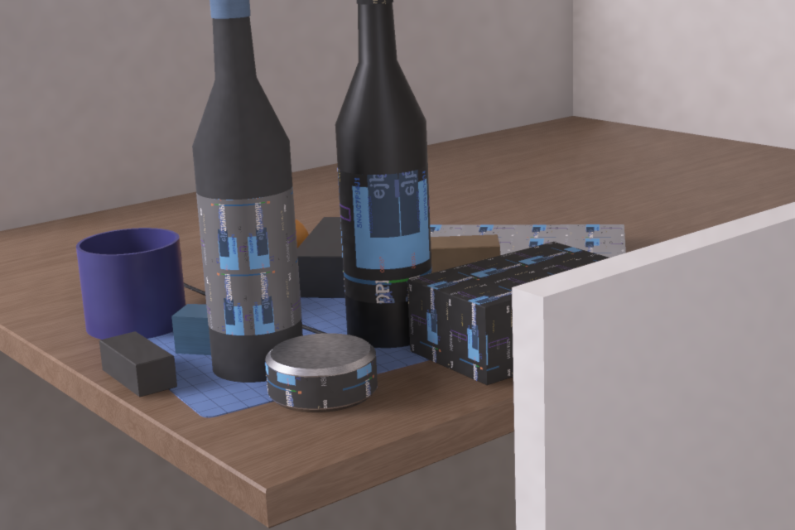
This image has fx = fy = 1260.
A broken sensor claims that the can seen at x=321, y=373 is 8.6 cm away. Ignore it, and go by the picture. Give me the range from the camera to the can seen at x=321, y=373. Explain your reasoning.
True size ~ 8.2 cm
Endpoints: (267, 377), (376, 368)
Apparent size = sqrt((376 - 267)**2 + (377 - 368)**2) = 109 px
Distance = focal length * true size / apparent size = 1260 * 8.2 / 109 = 94.8 cm
